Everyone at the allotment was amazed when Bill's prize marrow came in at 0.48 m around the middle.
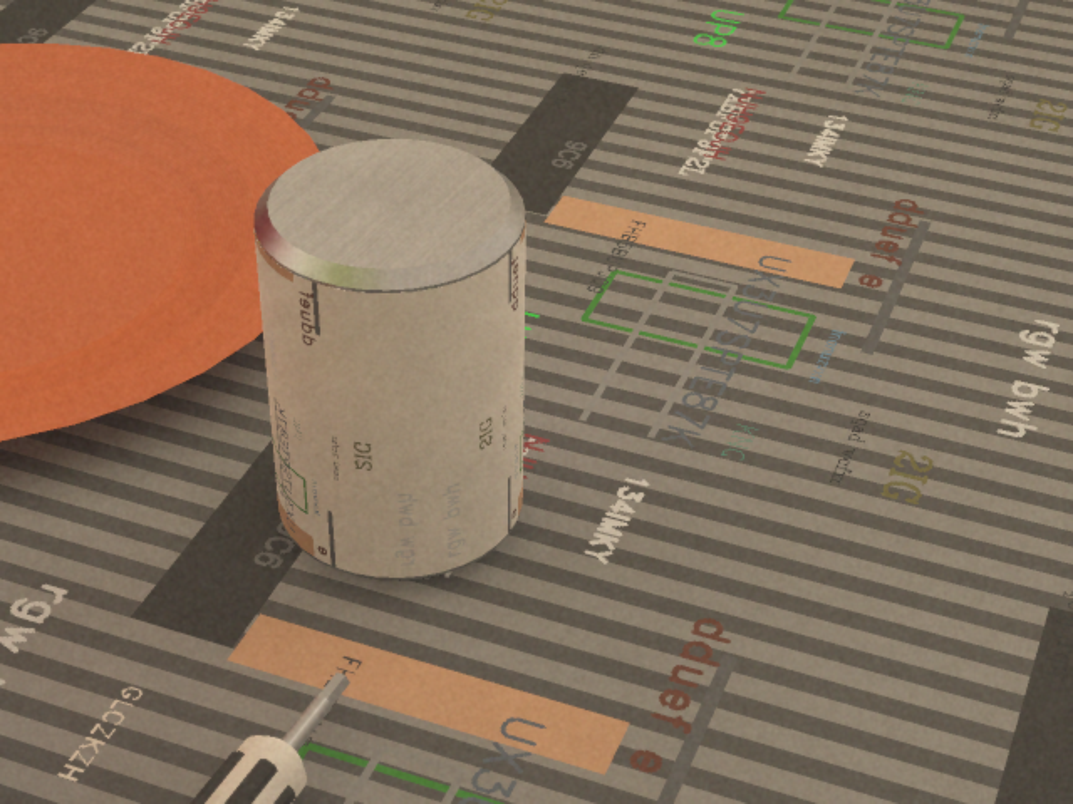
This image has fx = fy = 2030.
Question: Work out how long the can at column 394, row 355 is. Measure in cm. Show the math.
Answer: Distance ≈ 57.9 cm
Edges: (389, 139), (389, 580)
Span in the image = 580 - 139 = 441 px
True span = distance × span in the image / focal length = 57.9 × 441 / 2030 = 12.6 cm
